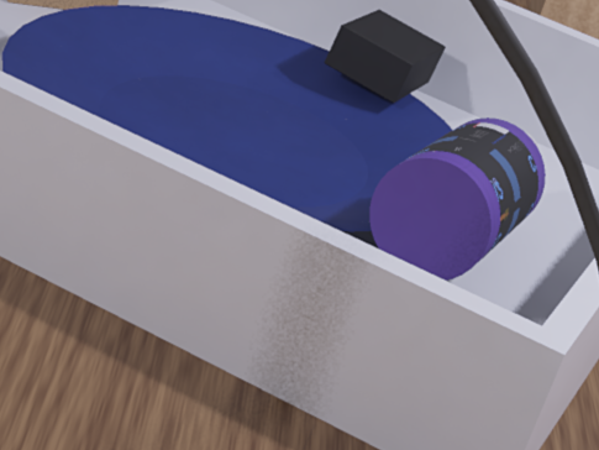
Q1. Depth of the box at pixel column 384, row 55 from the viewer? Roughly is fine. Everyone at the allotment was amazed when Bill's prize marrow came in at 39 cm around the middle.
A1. 89 cm

